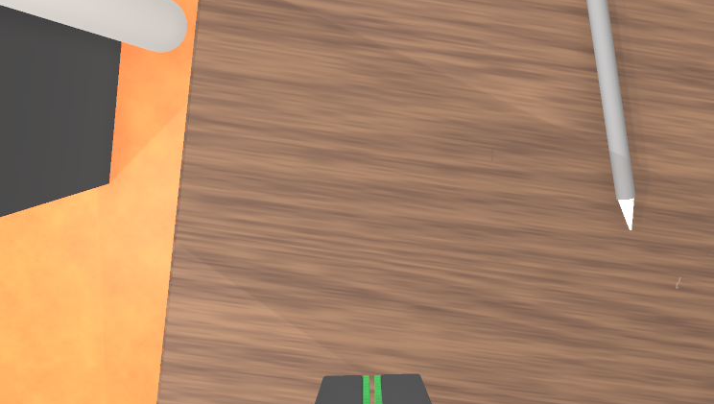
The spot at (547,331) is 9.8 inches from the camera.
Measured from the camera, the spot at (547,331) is 9.8 inches away.
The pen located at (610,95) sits 9.1 inches from the camera.
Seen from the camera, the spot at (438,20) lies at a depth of 9.1 inches.
